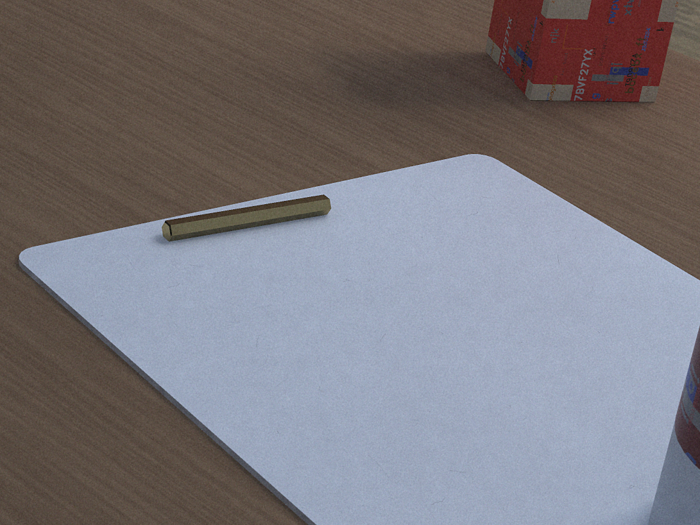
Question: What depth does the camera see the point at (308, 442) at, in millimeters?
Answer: 601mm

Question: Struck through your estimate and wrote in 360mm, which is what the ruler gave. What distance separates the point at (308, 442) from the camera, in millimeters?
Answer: 360mm

